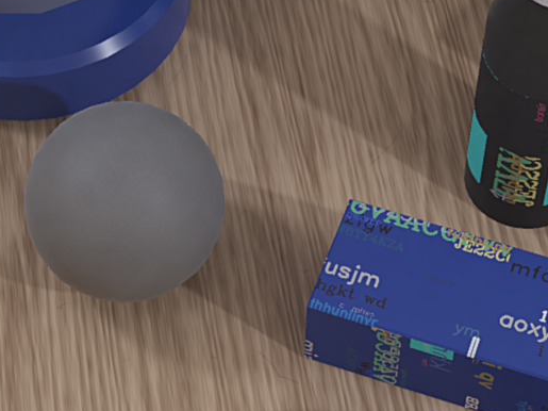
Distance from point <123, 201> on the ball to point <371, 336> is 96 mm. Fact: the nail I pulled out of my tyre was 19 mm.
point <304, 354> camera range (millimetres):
734
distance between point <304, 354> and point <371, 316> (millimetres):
39
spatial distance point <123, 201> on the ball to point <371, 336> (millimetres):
96
